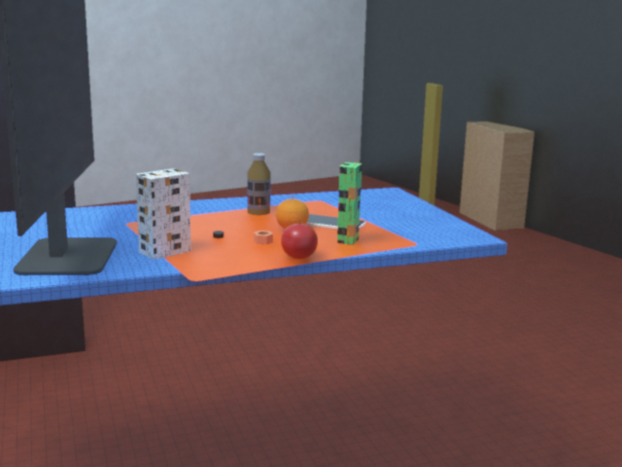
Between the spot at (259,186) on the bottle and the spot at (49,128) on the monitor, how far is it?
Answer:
About 0.61 metres
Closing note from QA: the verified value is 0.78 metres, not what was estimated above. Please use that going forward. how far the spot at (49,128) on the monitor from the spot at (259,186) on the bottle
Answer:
0.78 metres
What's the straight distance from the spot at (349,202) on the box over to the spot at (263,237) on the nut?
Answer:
About 0.26 metres
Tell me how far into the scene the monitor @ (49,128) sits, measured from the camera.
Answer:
About 1.79 metres
